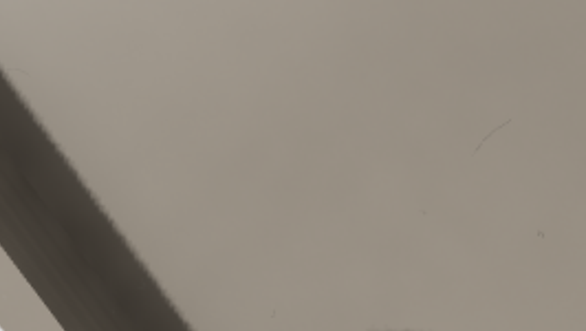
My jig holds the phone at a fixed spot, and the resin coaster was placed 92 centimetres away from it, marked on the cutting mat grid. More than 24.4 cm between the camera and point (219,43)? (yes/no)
No.

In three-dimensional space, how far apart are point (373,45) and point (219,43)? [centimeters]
It's about 2.3 cm.

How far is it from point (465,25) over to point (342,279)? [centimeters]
I get 4.3 cm.

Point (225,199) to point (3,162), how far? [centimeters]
3.3 cm or so.

